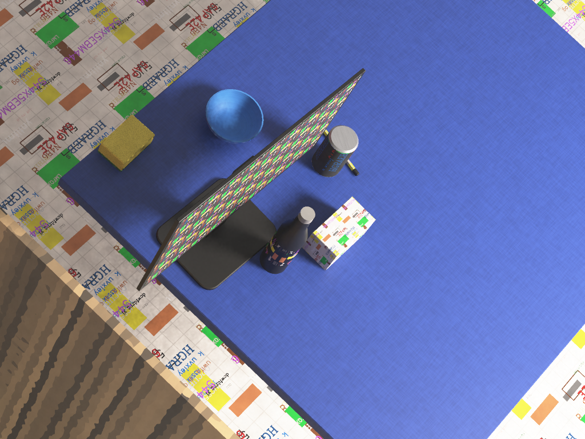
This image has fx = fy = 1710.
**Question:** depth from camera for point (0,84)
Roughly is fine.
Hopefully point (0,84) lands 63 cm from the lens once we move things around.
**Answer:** ~455 cm

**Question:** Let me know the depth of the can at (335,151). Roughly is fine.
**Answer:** ~354 cm

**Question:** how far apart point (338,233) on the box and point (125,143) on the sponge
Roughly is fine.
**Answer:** ~47 cm

